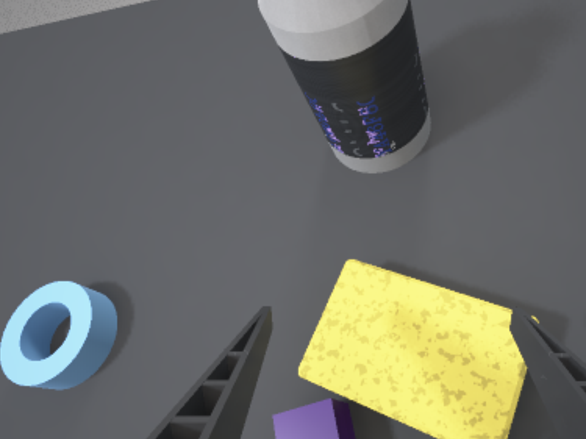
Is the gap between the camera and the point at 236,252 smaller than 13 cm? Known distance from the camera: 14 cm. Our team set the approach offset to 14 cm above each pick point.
no

